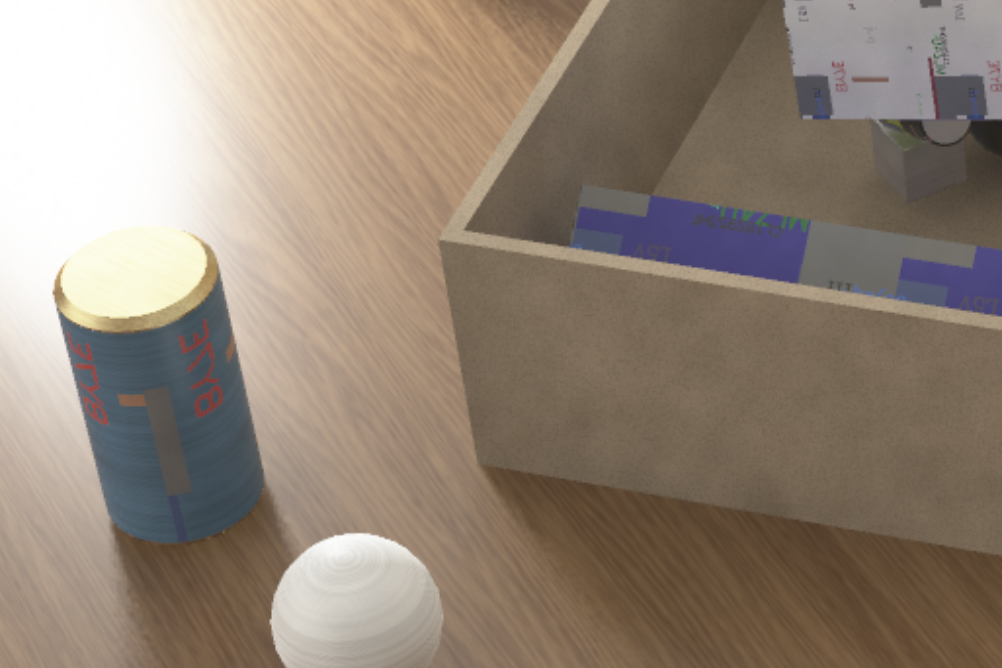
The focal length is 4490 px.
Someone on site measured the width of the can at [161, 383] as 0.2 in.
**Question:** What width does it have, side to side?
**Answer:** Roughly 0.2 feet. The 0.2 in figure must have the wrong number or unit.

